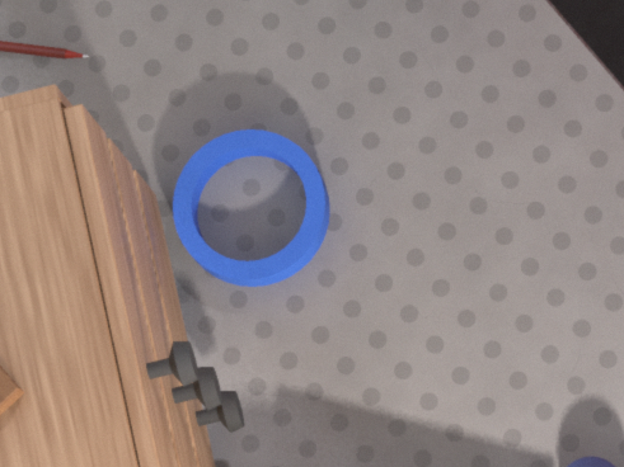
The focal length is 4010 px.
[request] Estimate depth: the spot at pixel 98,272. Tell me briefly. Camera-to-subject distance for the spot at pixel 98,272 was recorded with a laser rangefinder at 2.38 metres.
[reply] Along the camera's viewing axis, the spot at pixel 98,272 is 2.38 metres out.
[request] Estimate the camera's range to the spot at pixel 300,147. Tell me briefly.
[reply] Relative to the camera, the spot at pixel 300,147 sits at a depth of 2.63 metres.
